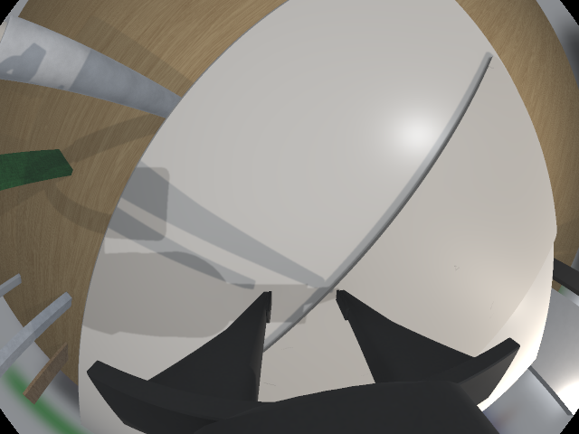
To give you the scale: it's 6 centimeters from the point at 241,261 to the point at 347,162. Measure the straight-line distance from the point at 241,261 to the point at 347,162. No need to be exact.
6 centimeters

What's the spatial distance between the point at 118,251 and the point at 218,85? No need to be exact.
~9 centimeters

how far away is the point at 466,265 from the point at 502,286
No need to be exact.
~7 centimeters

